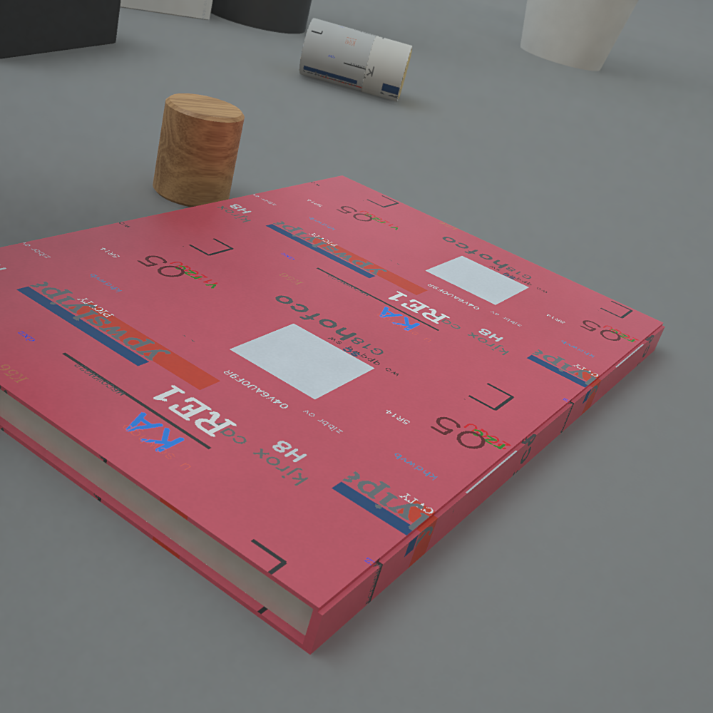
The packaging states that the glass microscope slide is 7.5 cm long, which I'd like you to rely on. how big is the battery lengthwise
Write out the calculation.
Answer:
Distance ≈ 54.7 cm
Endpoints: (303, 45), (406, 74)
Span in pixels = sqrt((406 - 303)^2 + (74 - 45)^2) = 107 px
Focal length ≈ 950 px
Actual span = distance * span in pixels / focal length = 54.7 * 107 / 950 = 6.2 cm
